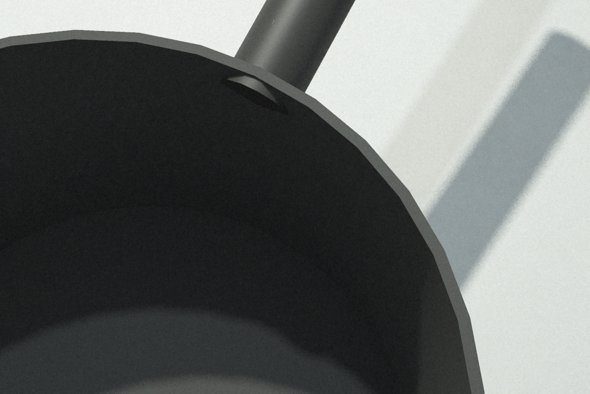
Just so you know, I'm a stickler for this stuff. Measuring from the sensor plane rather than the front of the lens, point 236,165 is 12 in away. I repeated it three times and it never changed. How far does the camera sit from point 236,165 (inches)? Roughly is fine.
12 in

